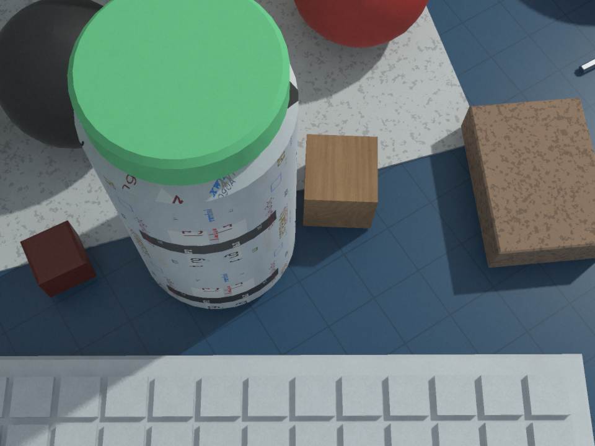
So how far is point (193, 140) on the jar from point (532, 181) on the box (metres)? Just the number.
0.187
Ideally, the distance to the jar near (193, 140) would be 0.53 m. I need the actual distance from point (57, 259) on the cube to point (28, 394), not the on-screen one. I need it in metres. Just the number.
0.056
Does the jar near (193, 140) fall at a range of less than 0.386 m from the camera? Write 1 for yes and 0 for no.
1
